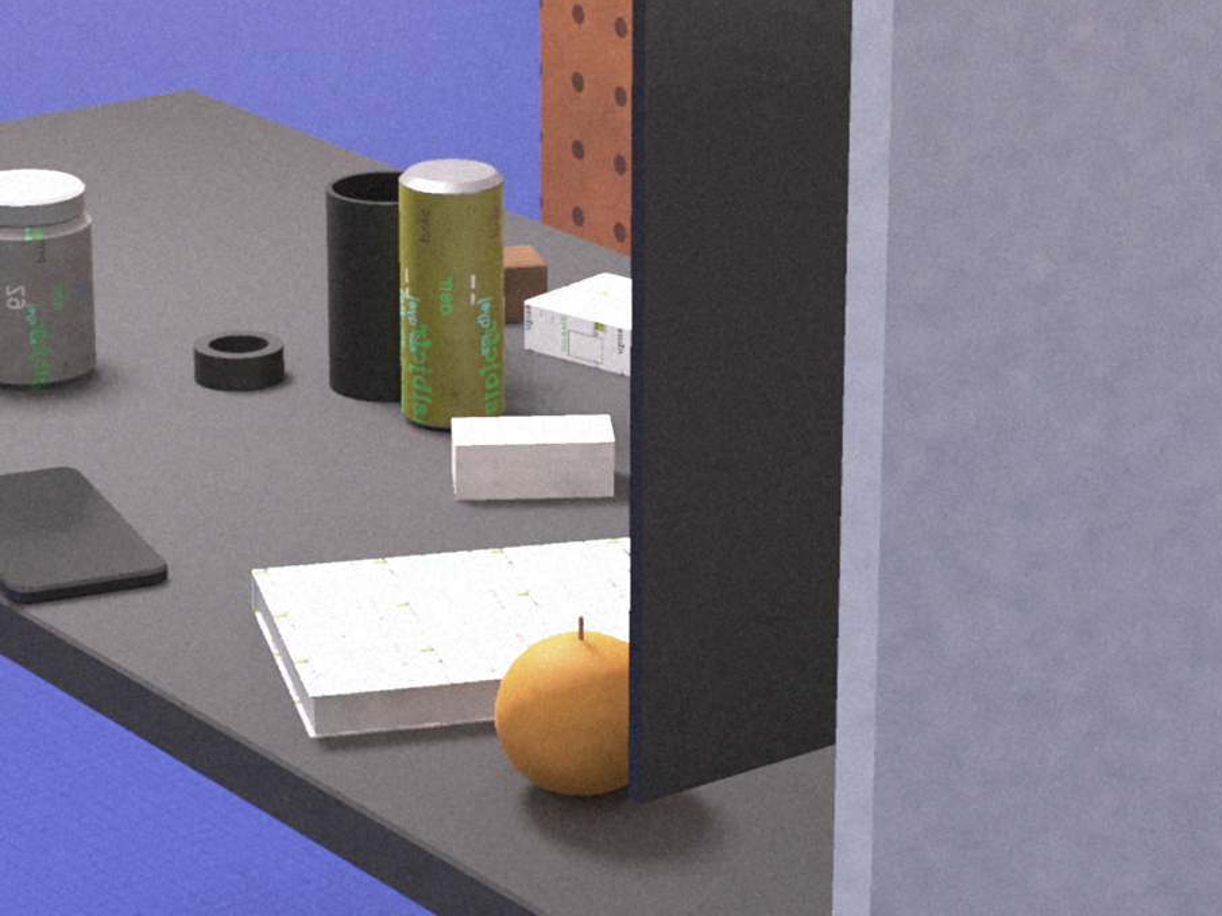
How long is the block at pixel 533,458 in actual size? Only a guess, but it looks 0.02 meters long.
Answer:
Approximately 0.08 meters
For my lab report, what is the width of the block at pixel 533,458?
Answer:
Approximately 0.04 meters
